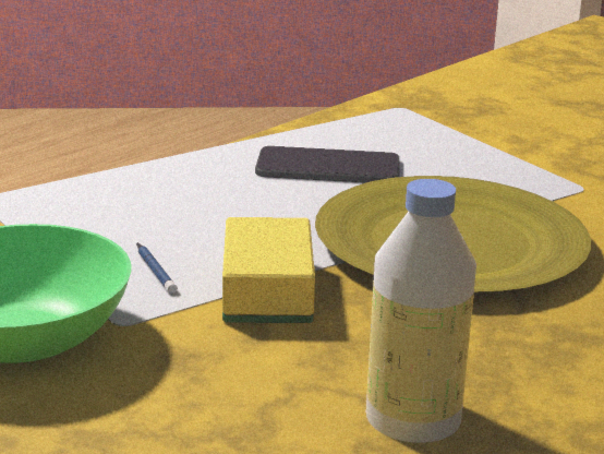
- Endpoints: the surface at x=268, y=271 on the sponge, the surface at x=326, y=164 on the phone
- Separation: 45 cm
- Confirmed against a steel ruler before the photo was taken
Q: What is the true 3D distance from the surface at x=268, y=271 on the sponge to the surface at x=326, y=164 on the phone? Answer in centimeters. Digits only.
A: 45
